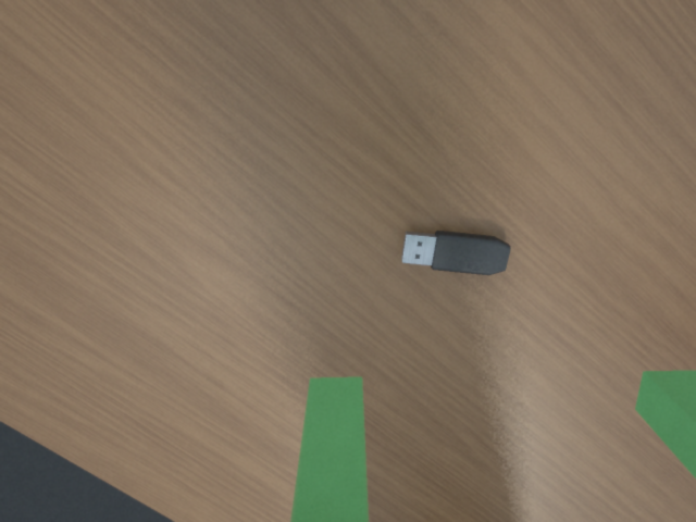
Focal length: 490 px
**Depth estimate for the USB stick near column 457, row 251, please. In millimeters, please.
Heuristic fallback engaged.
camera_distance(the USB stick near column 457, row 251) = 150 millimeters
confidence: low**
About 190 millimeters.

